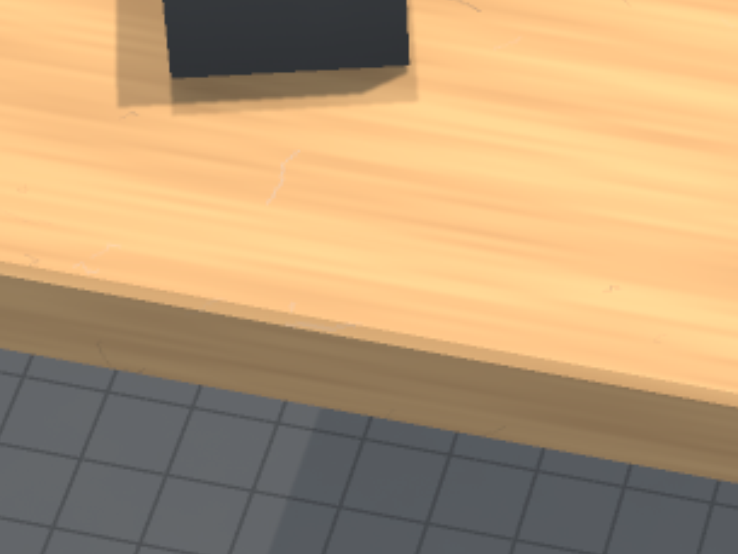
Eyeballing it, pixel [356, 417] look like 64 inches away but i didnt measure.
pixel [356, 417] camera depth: 78 inches
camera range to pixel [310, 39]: 37.7 inches
